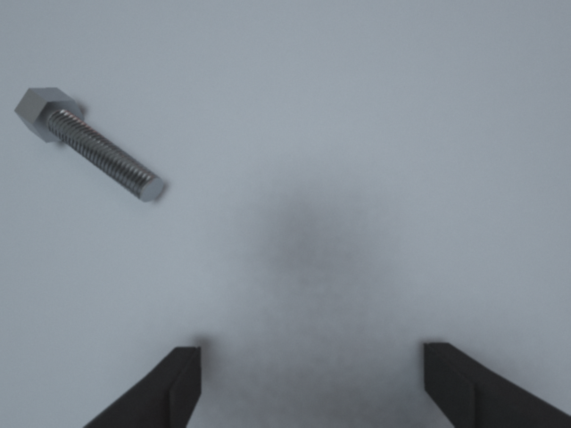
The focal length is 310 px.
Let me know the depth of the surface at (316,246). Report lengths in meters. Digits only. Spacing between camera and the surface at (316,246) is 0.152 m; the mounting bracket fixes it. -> 0.152
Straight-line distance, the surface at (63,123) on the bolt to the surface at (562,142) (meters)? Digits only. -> 0.236
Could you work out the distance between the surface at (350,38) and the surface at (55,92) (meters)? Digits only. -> 0.153
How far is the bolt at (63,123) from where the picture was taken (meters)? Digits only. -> 0.154
